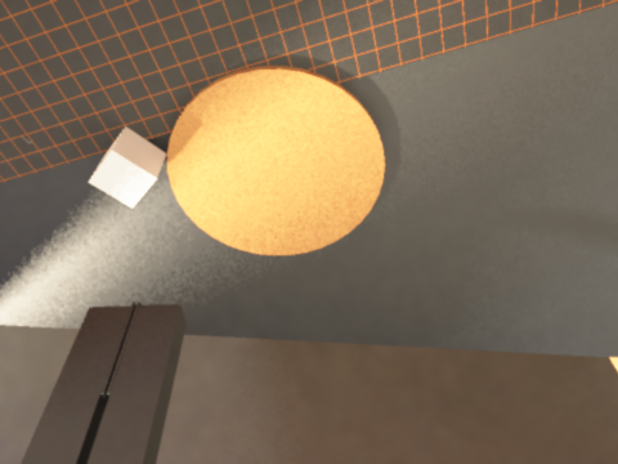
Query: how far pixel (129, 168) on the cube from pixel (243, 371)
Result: ~0.382 m.
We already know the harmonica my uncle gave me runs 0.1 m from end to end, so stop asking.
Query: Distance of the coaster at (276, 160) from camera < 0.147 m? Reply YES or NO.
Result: NO.
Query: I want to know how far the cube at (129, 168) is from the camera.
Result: ~0.194 m.
